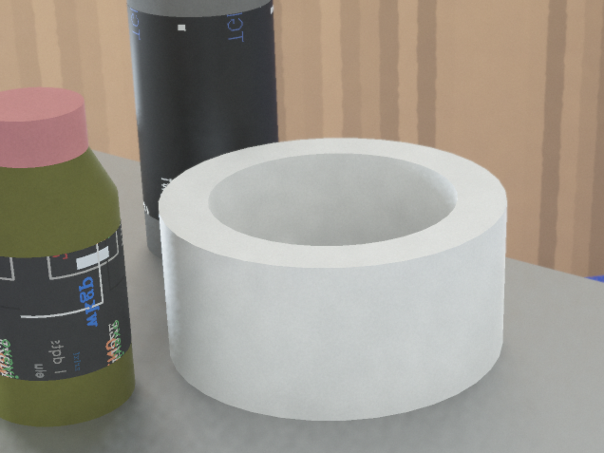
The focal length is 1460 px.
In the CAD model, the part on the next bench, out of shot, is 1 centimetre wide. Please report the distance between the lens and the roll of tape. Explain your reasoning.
Physical size: about 10.1 cm
Edge pixels: (164, 279), (503, 279)
Size in the image = 503 - 164 = 339 px
Distance = focal length * physical size / size in the image = 1460 * 10.1 / 339 = 43.5 cm
